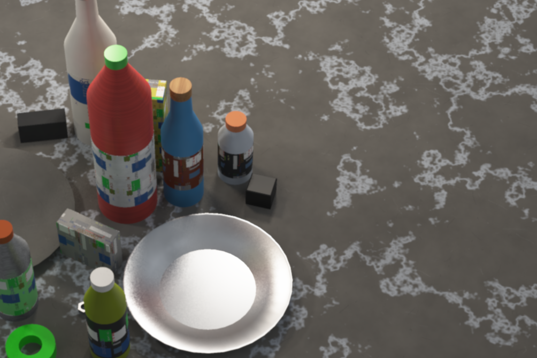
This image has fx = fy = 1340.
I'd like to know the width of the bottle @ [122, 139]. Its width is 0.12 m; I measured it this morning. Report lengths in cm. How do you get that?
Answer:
Real size = 12.0 cm (as stated)
There's nothing to calculate: the width is 12.0 cm.
